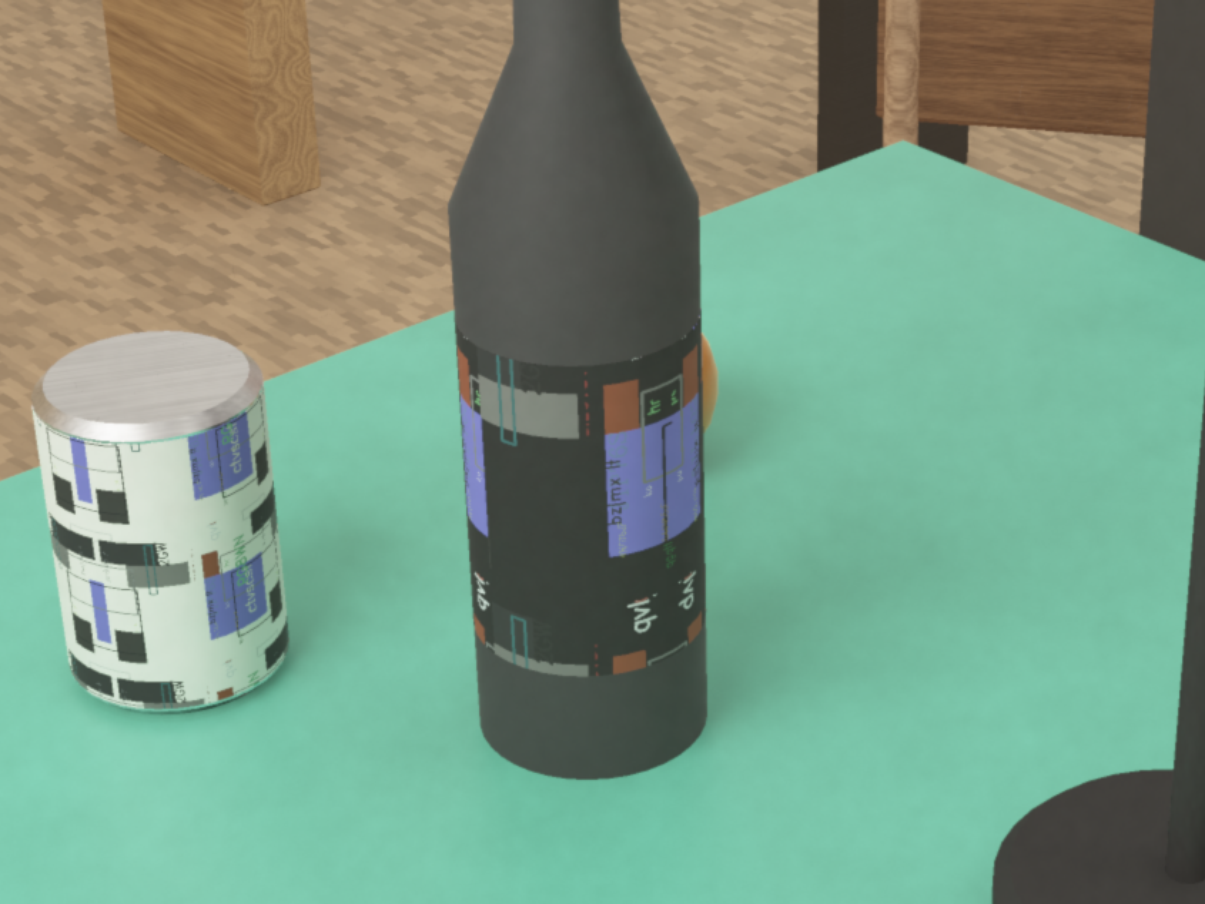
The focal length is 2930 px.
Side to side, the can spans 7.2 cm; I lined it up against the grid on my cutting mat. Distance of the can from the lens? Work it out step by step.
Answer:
Actual size = 7.2 cm (from the question)
Opposite edges: (52, 538), (275, 506)
Size in pixels = √((275 − 52)² + (538 − 506)²) = 225 px
Depth = focal length × actual size ÷ size in pixels = 2930 × 7.2 ÷ 225 = 93.8 cm
